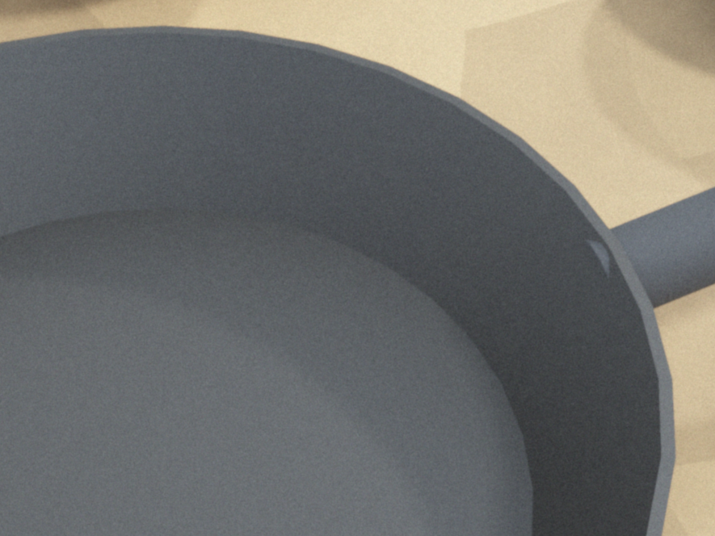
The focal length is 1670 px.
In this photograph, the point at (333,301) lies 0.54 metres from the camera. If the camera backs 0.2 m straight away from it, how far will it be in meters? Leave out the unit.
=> 0.74
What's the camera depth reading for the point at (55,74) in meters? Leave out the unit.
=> 0.552
